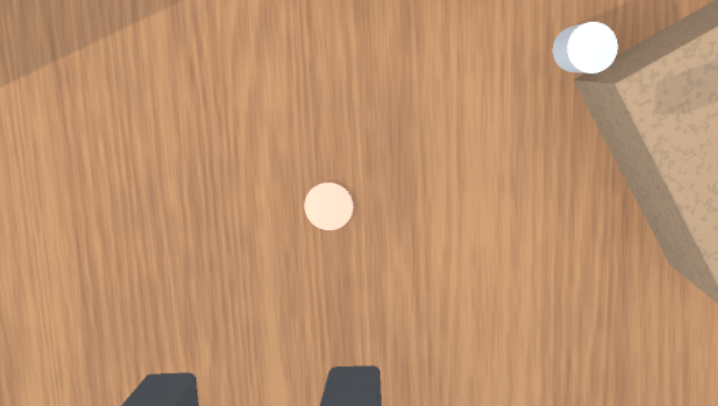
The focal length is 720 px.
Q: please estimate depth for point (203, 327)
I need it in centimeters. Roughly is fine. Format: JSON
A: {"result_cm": 34}
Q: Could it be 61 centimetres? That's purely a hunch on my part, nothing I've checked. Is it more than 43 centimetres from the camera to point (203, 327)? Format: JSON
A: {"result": false}
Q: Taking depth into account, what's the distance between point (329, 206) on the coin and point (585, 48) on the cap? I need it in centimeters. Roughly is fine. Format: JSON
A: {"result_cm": 13}
